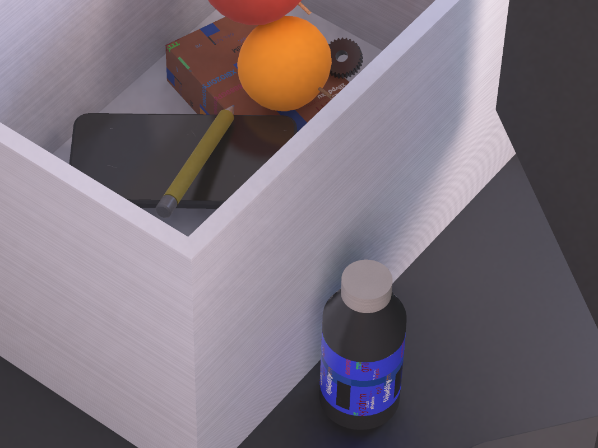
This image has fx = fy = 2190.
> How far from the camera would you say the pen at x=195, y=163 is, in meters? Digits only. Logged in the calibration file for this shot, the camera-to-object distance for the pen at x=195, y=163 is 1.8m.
1.8
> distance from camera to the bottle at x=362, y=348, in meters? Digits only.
1.65
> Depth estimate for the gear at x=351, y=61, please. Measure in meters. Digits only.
1.9
